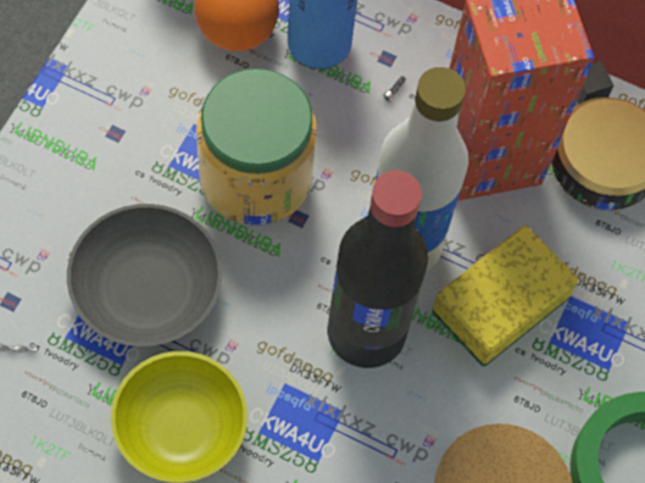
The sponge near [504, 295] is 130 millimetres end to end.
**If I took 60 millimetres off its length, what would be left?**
It works out to 70 millimetres.

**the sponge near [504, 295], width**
86 millimetres

